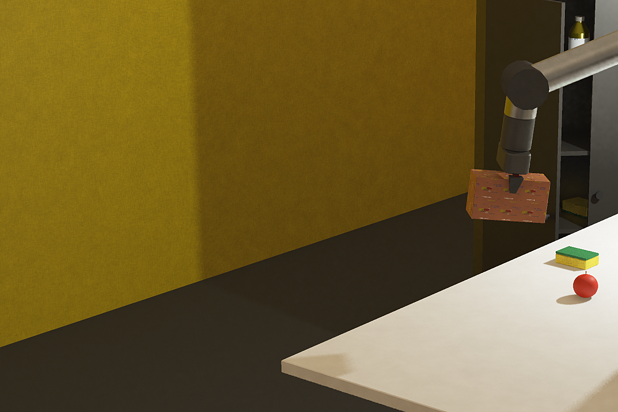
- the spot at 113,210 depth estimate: 5.8 m
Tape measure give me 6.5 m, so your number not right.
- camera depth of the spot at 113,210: 6.5 m
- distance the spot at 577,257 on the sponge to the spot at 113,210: 2.6 m
